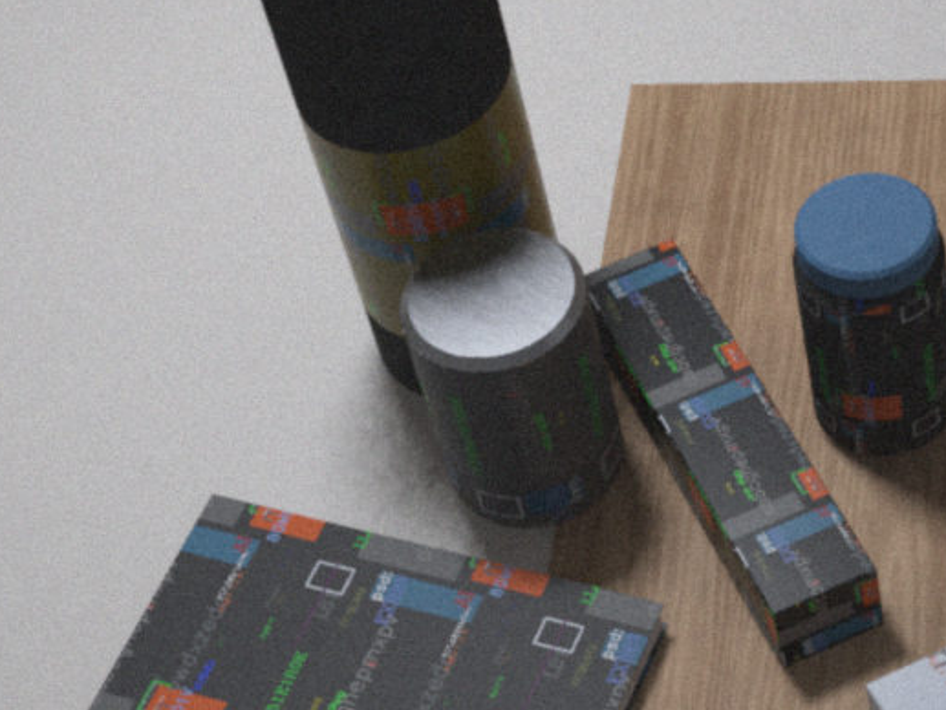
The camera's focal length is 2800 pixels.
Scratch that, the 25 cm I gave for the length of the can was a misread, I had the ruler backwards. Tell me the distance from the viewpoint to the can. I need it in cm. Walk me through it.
True size ≈ 12.5 cm
Edge pixels: (472, 235), (562, 521)
Apparent size = sqrt((562 - 472)^2 + (521 - 235)^2) = 300 px
Depth = focal length * true size / apparent size = 2800 * 12.5 / 300 = 116.7 cm
